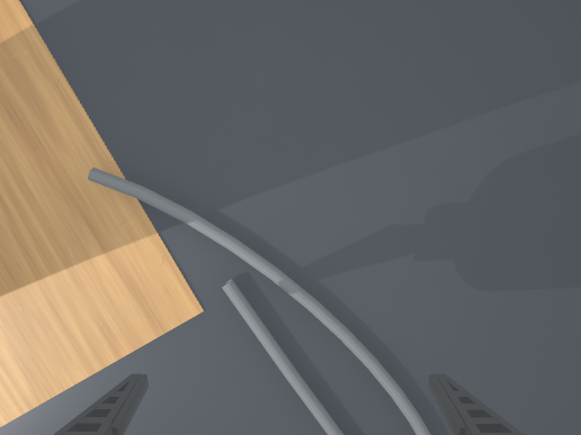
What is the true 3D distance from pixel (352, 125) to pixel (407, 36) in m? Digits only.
0.054
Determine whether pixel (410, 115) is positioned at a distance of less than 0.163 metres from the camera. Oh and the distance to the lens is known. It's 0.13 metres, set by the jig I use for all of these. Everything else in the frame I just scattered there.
Yes.
